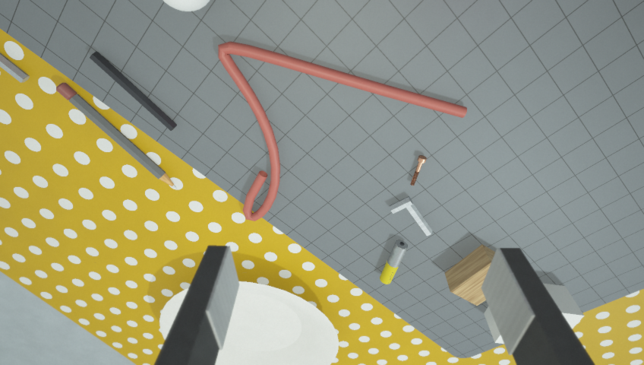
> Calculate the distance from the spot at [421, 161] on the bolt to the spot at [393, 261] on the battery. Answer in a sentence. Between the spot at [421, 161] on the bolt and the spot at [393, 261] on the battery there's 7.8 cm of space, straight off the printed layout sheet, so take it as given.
The answer is 7.8 cm.
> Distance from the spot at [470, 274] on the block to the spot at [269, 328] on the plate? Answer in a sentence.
It comes to 17.3 cm.
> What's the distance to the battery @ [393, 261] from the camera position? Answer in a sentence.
That's 23.5 cm.
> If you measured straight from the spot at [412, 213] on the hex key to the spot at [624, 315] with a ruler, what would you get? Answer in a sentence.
It comes to 20.3 cm.
